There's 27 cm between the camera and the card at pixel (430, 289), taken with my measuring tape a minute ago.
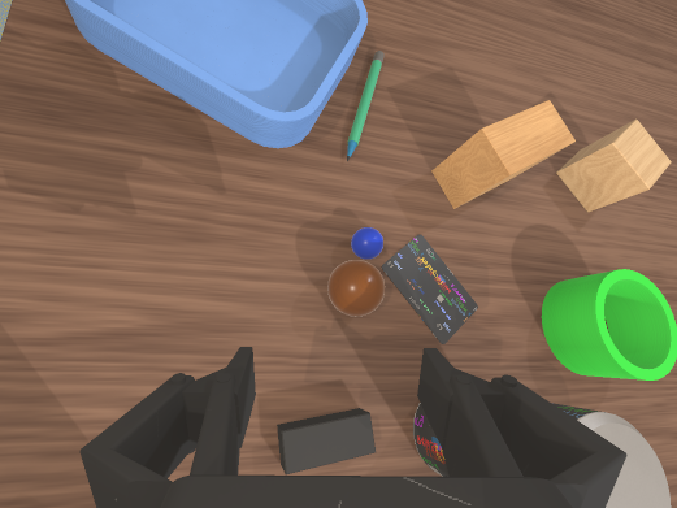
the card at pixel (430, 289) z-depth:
27 cm.
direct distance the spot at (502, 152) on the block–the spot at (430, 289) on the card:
11.3 cm.
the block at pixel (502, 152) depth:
25.1 cm.
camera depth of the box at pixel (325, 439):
19.2 cm.
